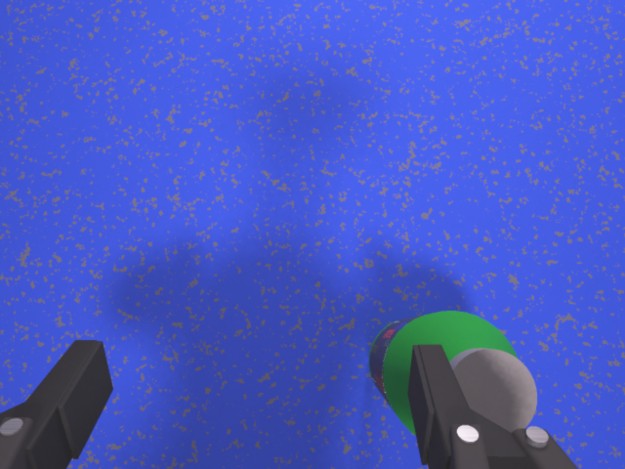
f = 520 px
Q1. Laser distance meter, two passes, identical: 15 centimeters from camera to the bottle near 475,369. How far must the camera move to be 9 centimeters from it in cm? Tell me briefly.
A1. That would be 6 centimeters.

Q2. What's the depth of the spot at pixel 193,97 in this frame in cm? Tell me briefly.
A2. That's 34.9 centimeters.

